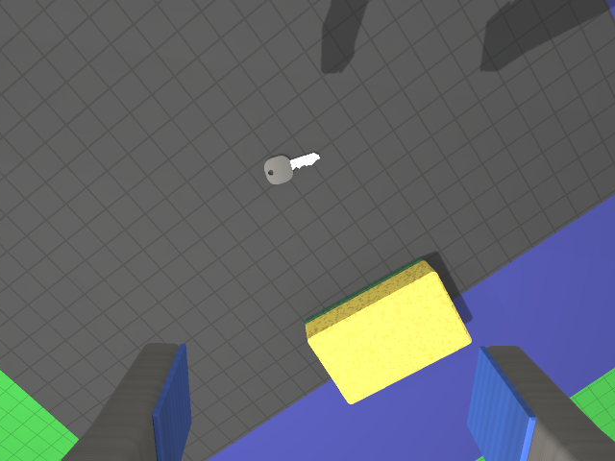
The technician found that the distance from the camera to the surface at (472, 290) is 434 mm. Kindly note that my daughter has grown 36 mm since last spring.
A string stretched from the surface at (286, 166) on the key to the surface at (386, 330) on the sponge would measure 165 mm.
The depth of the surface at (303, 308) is 422 mm.
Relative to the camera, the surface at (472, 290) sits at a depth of 434 mm.
